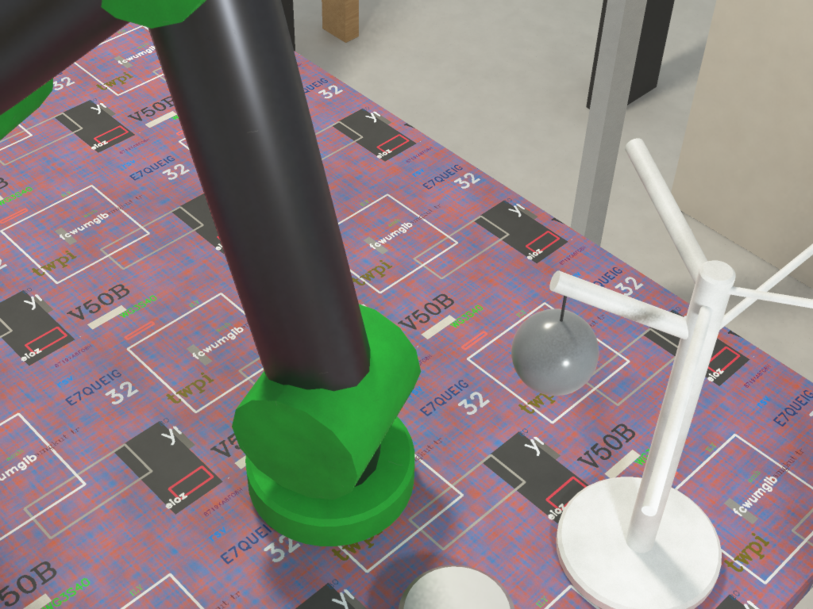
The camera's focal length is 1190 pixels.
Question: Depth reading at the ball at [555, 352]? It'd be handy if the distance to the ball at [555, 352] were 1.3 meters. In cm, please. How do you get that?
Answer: Actual span ≈ 5.5 cm
Edges: (524, 321), (585, 382)
Apparent span = √((585 − 524)² + (382 − 321)²) = 86 px
Distance from the camera = focal length × actual span ÷ apparent span = 1190 × 5.5 ÷ 86 = 76.1 cm
